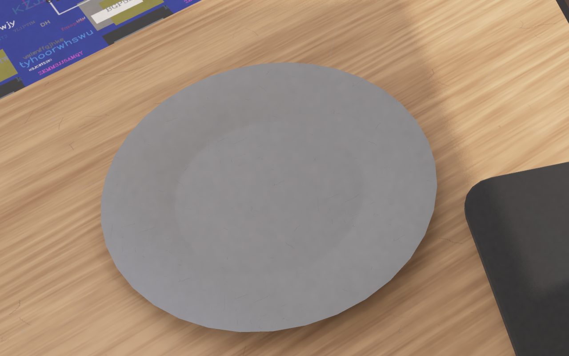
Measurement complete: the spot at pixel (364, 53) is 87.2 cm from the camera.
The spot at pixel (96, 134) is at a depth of 84.6 cm.
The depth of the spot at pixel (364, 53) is 87.2 cm.
